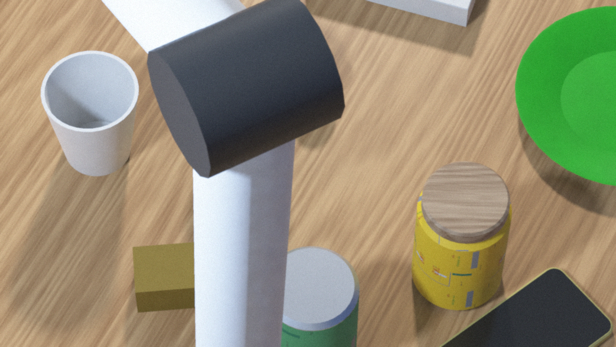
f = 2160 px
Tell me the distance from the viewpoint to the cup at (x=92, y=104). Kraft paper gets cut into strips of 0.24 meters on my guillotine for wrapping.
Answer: Estimated at 1.85 meters.
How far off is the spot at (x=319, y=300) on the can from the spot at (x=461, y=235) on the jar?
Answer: Just about 0.12 meters.
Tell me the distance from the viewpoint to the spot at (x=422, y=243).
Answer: Looks like 1.71 meters.
